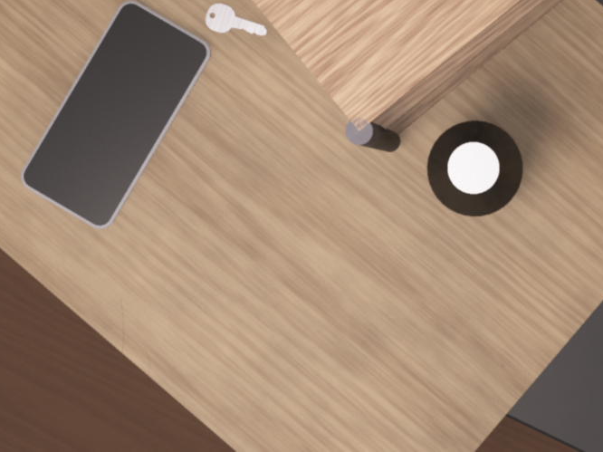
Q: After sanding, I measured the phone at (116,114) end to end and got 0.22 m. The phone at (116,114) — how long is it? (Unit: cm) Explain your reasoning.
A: Actual size = 22.0 cm (from the question)
There's nothing to calculate: the length is 22.0 cm.
